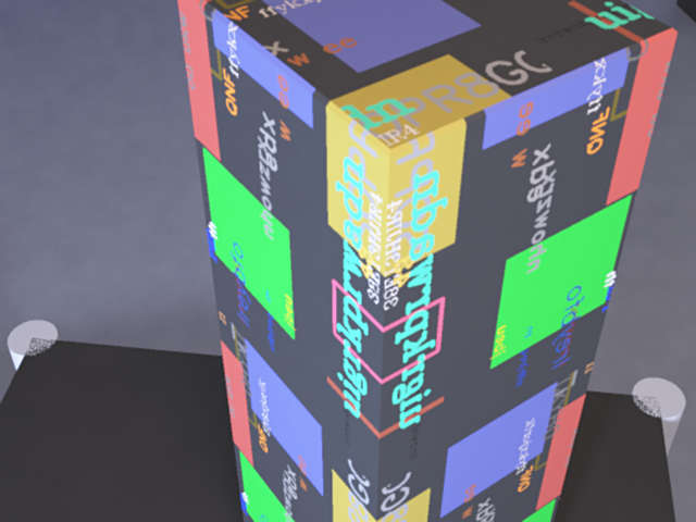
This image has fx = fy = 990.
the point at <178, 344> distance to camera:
73.2 inches
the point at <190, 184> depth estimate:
87.2 inches
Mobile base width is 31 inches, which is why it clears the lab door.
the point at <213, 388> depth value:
15.1 inches
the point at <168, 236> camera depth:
82.1 inches
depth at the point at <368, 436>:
8.1 inches
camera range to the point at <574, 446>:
14.3 inches
